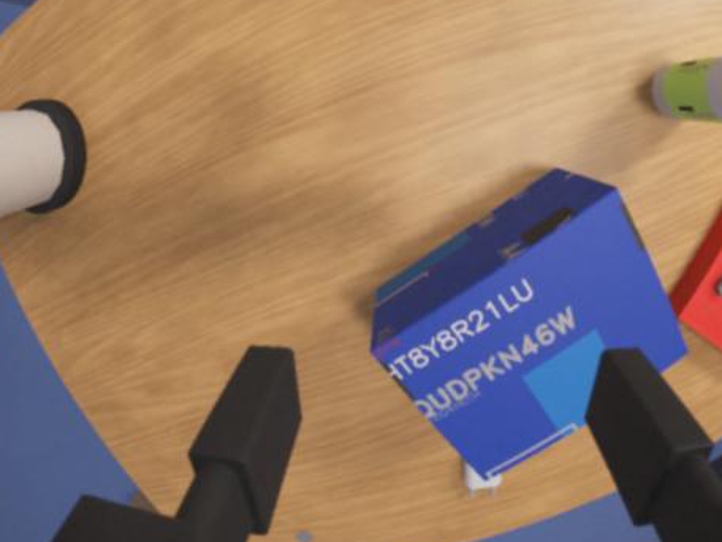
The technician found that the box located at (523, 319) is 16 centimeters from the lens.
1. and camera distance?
16 centimeters.
